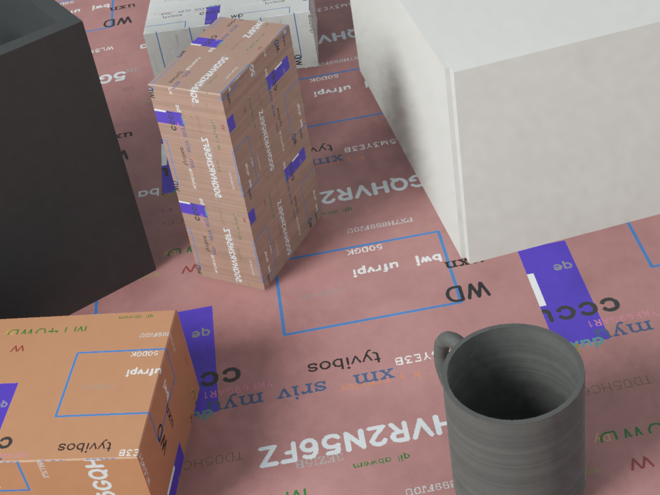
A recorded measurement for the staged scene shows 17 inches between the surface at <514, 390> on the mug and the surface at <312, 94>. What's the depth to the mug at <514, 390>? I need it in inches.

26.7 inches.

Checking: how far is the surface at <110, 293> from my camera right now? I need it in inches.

33.6 inches.

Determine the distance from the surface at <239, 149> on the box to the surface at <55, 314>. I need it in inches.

7.4 inches.

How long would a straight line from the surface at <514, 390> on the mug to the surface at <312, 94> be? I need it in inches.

17 inches.

